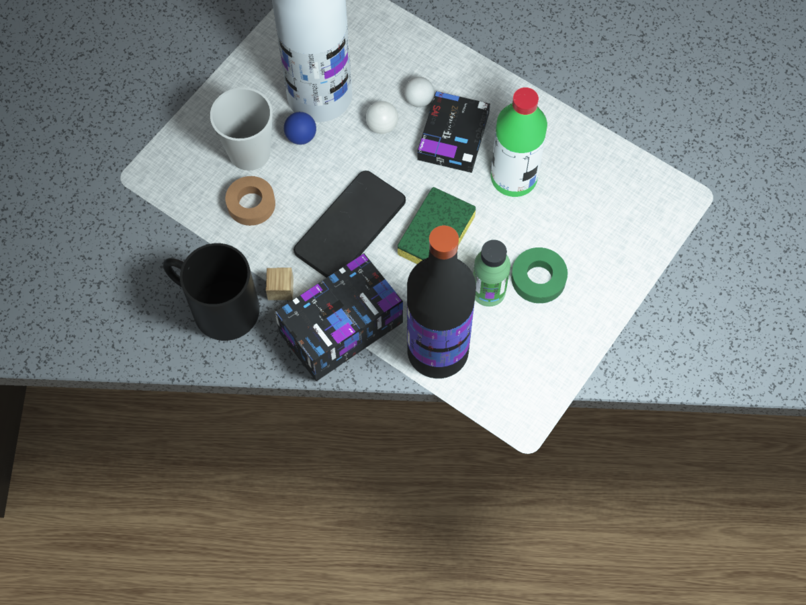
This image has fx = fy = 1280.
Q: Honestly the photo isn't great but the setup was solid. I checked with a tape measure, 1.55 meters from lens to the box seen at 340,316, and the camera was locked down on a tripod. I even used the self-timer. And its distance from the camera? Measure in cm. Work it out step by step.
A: Distance from the camera: about 155.0 cm (as stated)
Answer: 155.0 cm
